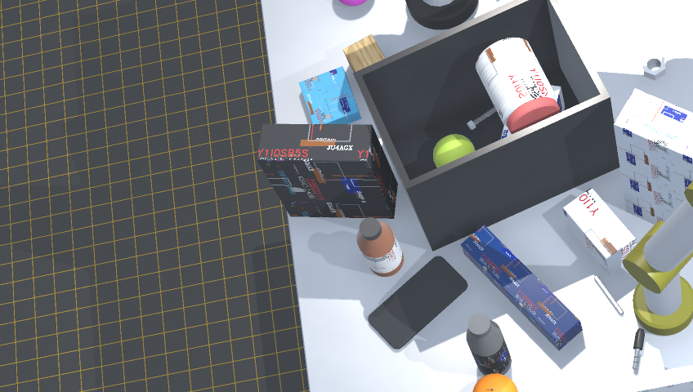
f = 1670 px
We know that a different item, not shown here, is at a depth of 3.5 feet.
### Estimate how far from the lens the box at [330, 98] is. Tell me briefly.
Roughly 8.4 feet.

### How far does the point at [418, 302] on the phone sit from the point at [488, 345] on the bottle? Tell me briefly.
My estimate is 0.6 feet.

